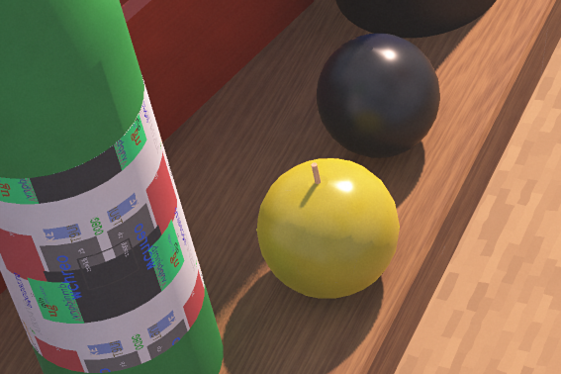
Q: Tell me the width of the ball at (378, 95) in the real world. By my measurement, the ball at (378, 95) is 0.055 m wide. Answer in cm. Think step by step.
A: Real size = 5.5 cm, as given
There's nothing to calculate: the width is 5.5 cm.
